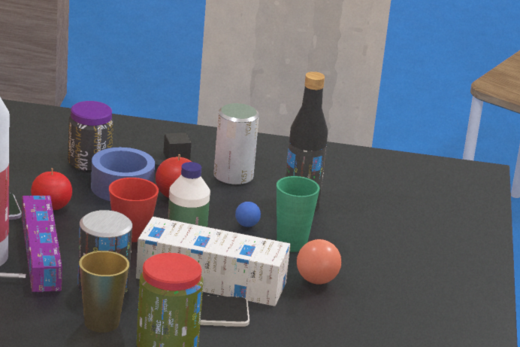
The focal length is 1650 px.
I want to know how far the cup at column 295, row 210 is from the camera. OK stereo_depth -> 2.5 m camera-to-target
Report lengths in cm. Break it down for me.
Depth = 250.0 cm (given)
Answer: 250.0 cm
